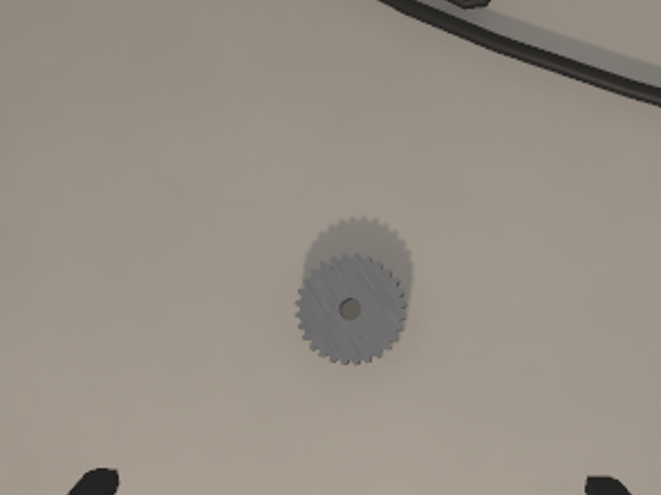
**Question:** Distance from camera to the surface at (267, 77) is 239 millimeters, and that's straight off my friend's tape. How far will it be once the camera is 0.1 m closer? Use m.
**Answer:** 0.139 m

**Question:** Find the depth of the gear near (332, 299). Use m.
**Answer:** 0.212 m

